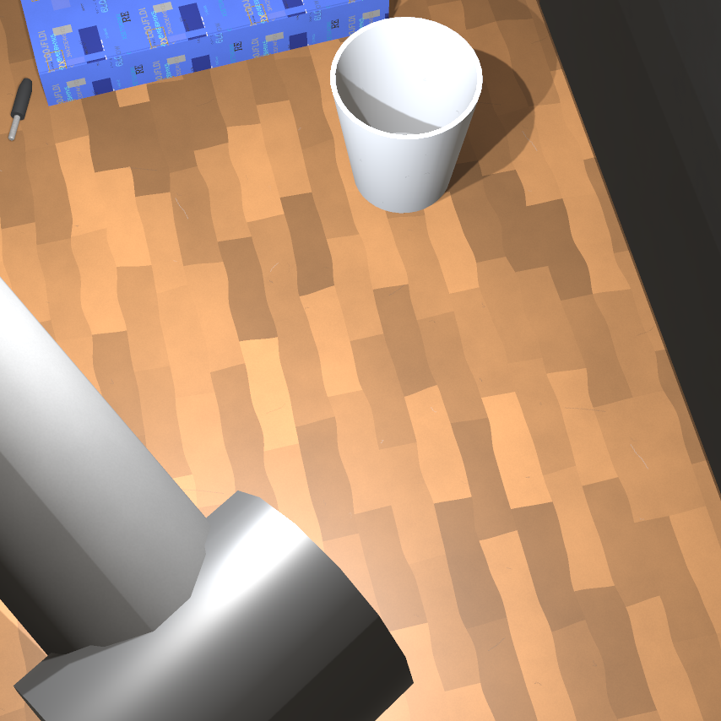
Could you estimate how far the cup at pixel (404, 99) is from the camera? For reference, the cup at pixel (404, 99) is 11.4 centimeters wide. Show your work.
Real span ≈ 11.4 cm (as stated)
Opposite edges: (342, 129), (478, 95)
Span in pixels = √((478 - 342)² + (129 - 95)²) = 140 px
Focal length ≈ 1490 px
Distance from the camera = focal length · real span / span in pixels = 1490 · 11.4 / 140 = 121.3 cm
